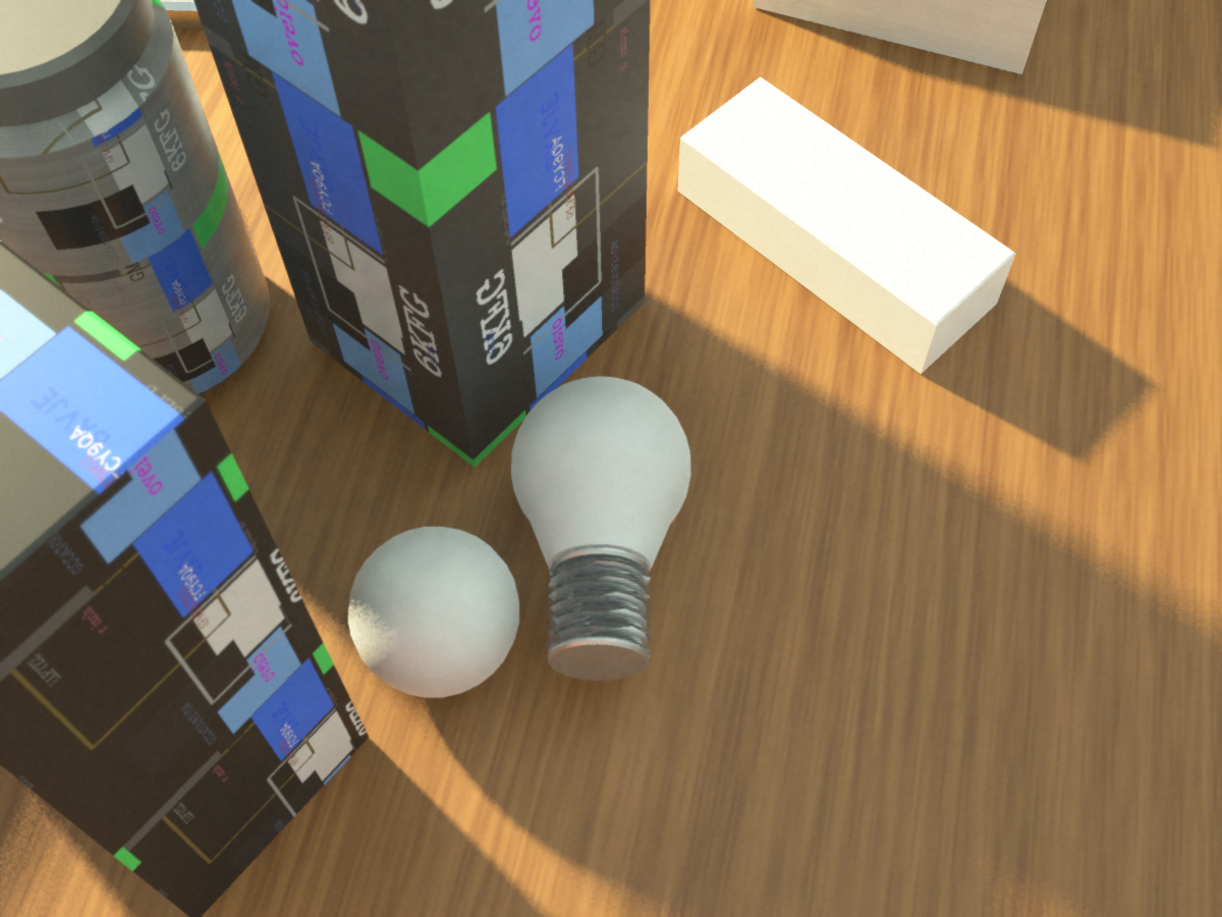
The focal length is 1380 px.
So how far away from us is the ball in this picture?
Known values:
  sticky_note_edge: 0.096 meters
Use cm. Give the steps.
Real size ≈ 4.1 cm
Edge pixels: (348, 612), (518, 612)
Apparent size = 518 - 348 = 170 px
Depth = focal length × real size / apparent size = 1380 × 4.1 / 170 = 33.3 cm
